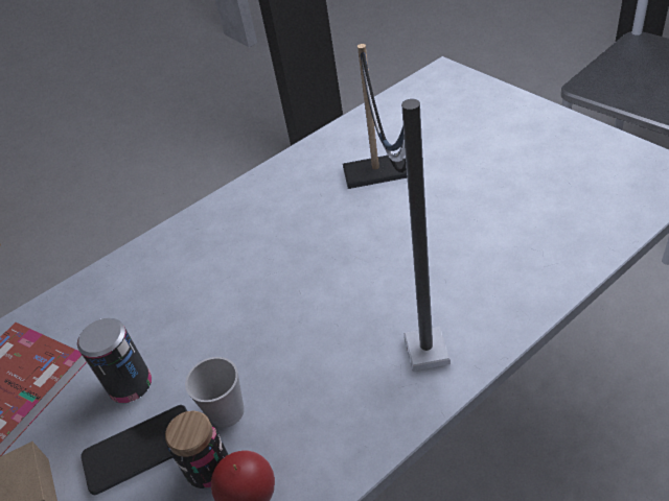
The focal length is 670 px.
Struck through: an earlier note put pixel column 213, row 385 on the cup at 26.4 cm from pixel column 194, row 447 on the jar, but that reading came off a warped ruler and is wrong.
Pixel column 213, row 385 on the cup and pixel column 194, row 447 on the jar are 14.5 cm apart.
